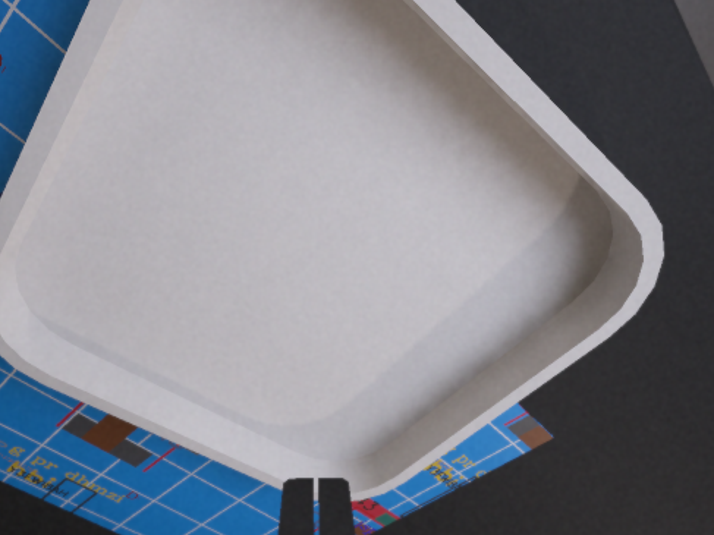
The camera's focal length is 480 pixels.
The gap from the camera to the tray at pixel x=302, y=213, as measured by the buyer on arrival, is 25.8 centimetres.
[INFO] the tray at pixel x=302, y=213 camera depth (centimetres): 25.8
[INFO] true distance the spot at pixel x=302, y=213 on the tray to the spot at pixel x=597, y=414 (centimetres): 27.7
